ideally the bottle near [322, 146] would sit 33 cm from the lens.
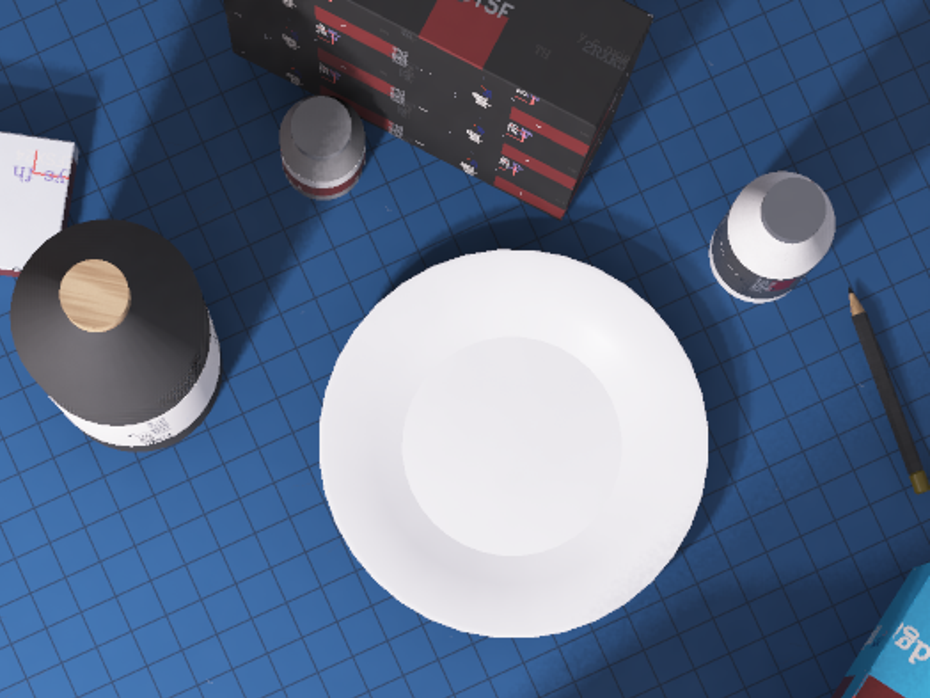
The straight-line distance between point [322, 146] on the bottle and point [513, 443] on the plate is 20 cm.
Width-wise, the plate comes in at 20 cm.
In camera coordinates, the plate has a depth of 189 cm.
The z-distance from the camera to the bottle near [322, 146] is 180 cm.
